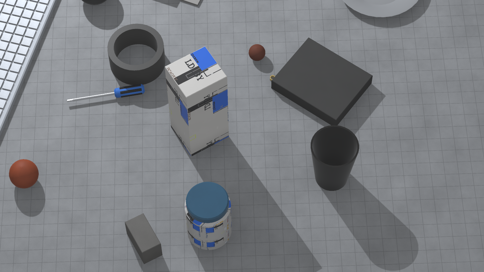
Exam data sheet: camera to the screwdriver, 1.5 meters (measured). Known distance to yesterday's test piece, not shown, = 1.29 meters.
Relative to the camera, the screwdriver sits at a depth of 1.5 meters.
